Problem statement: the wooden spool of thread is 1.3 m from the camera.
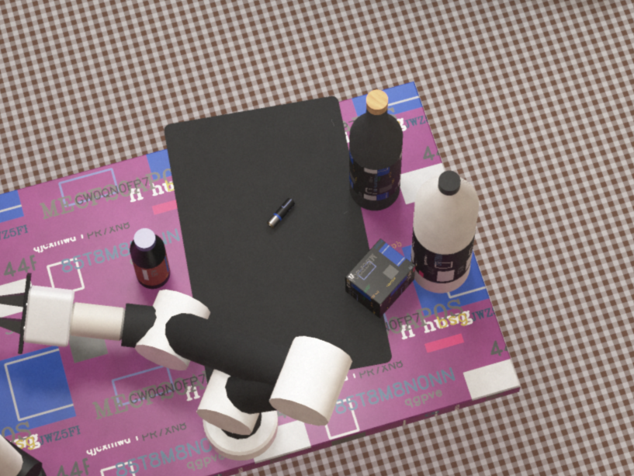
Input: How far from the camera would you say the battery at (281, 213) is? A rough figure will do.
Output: ~3 m
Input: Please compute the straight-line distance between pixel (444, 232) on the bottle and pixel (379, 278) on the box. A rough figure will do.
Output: ~0.2 m
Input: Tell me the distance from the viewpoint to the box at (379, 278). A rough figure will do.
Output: ~3 m
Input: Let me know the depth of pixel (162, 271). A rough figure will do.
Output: ~3 m
